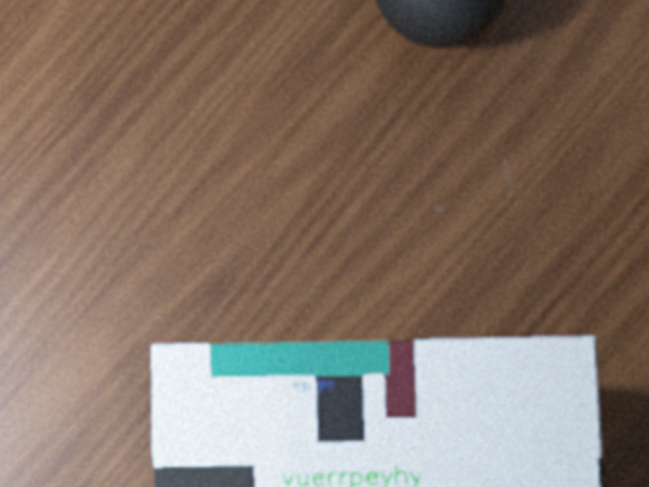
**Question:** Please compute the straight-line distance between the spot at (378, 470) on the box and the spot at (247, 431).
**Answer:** About 37 millimeters

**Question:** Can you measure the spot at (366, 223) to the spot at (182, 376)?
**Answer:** About 110 millimeters

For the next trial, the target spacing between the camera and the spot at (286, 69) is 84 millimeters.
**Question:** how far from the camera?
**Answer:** About 728 millimeters

